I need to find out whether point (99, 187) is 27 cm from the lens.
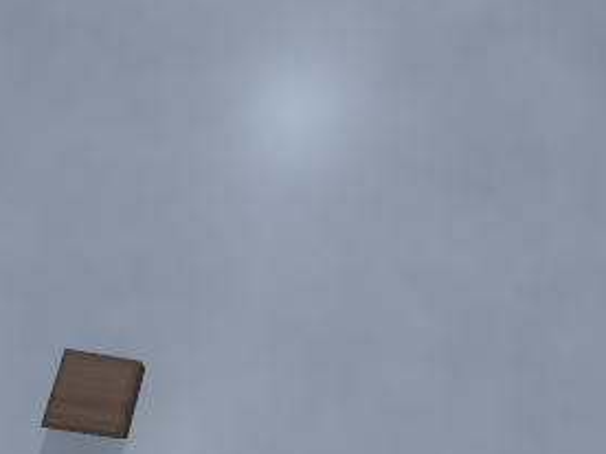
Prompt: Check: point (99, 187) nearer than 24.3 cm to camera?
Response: yep

